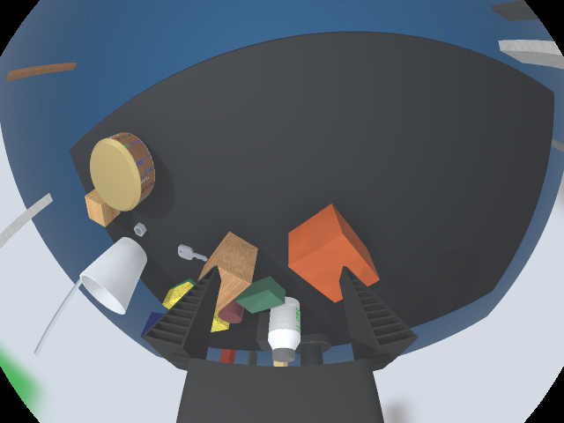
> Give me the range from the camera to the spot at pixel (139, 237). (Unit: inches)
9 inches
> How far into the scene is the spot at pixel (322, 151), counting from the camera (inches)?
7 inches
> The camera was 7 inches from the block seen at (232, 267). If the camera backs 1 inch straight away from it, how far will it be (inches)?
8 inches
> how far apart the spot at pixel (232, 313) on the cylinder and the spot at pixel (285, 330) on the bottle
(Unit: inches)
3 inches
